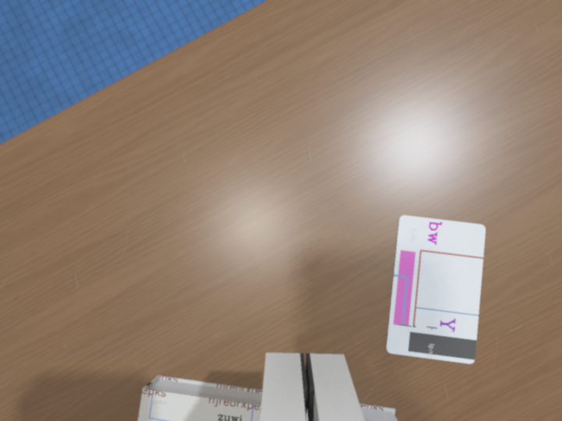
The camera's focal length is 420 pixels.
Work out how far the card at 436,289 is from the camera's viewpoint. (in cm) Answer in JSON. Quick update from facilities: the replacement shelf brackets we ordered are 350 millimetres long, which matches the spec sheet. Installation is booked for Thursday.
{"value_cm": 26.3}
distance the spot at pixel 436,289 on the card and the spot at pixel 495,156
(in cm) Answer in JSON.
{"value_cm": 9.3}
